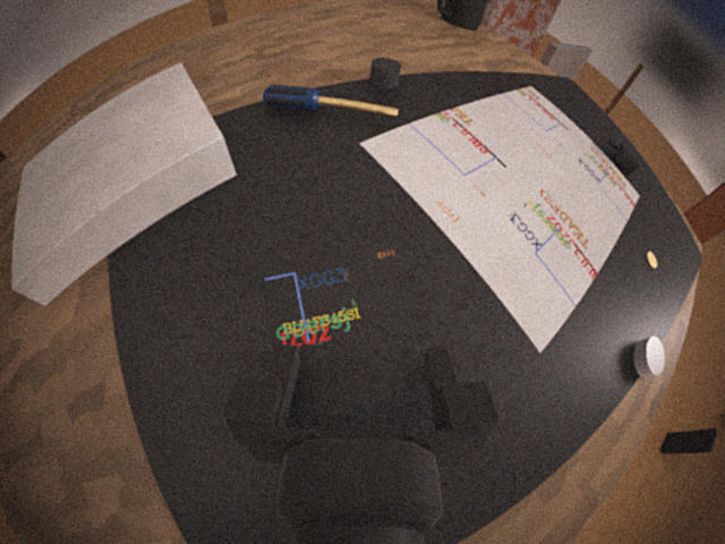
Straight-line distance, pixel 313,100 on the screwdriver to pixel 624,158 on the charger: 39 centimetres.
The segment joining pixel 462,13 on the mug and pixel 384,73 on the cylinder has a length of 30 centimetres.
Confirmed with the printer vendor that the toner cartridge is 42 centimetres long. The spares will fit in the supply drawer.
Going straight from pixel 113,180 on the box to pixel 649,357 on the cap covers 44 centimetres.
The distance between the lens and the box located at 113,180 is 15 centimetres.
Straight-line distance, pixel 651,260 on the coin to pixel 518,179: 19 centimetres.
